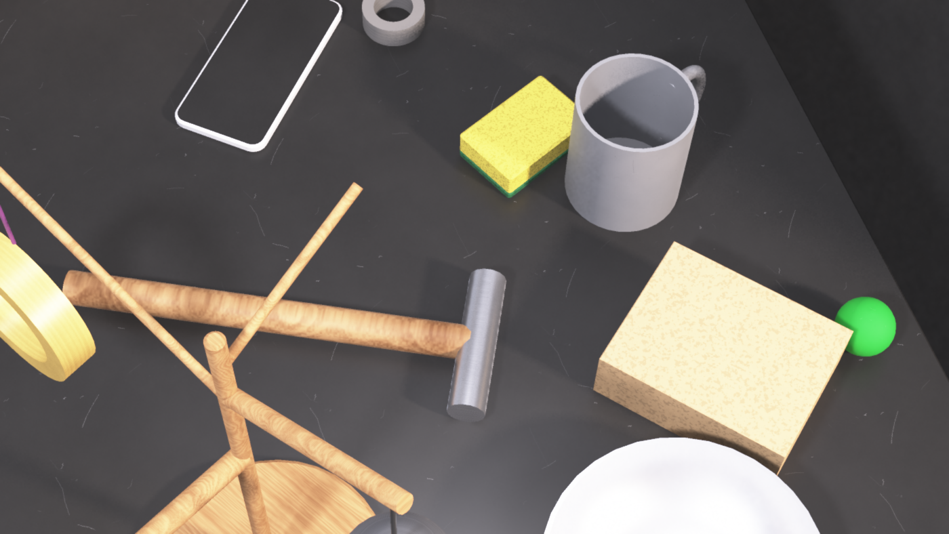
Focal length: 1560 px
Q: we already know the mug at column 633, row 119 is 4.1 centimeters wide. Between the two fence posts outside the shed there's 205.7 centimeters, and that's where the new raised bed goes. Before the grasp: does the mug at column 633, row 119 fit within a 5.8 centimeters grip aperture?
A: Yes.
